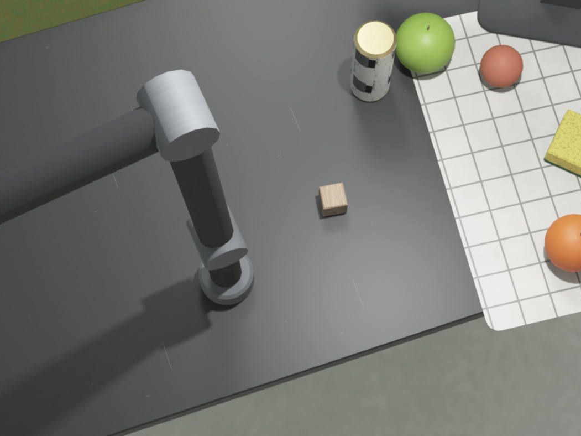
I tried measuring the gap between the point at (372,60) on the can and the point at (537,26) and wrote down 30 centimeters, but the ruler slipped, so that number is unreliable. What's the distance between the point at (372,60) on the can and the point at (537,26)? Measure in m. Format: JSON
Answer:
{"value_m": 0.28}
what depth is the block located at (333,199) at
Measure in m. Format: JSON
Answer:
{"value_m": 1.4}
